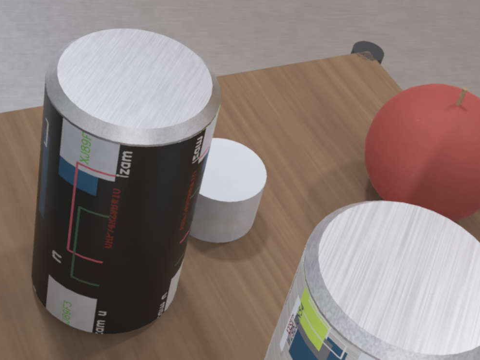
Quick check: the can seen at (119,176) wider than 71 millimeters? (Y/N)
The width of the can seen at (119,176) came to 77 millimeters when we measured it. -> Y.
